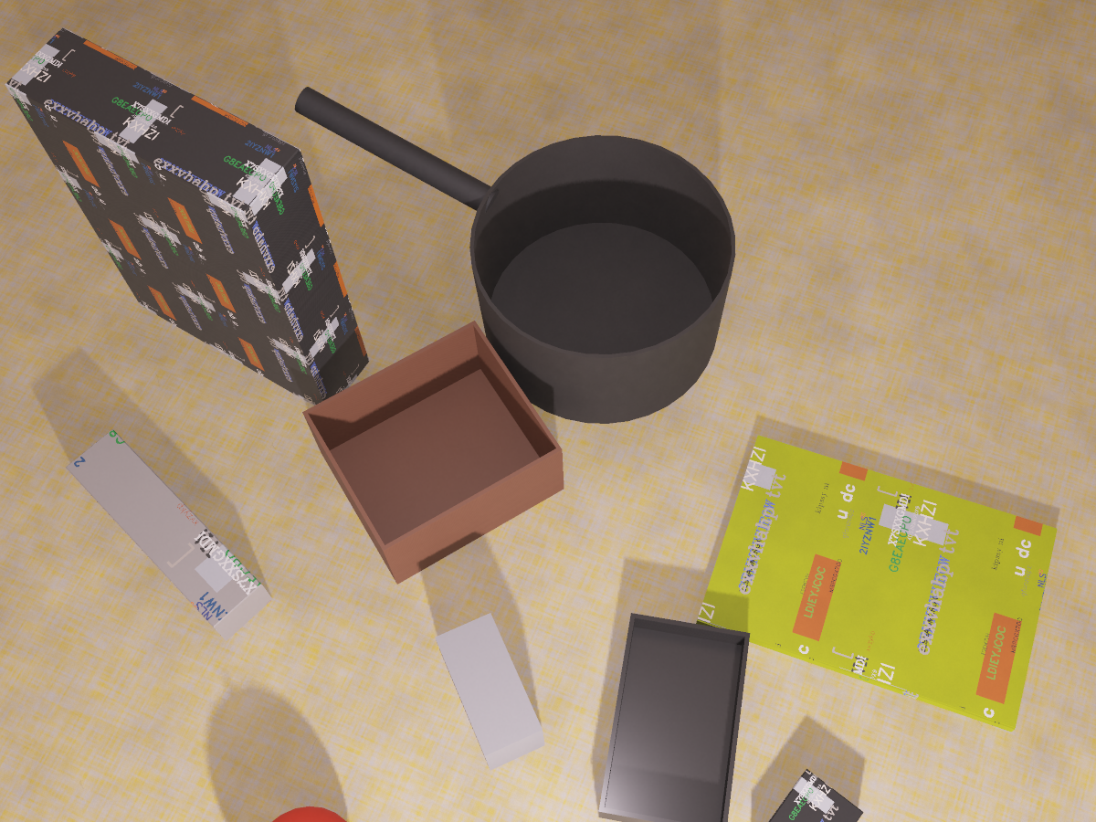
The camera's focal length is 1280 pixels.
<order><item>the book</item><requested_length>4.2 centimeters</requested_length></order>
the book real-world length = 23.2 centimeters
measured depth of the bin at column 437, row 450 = 101.1 centimeters
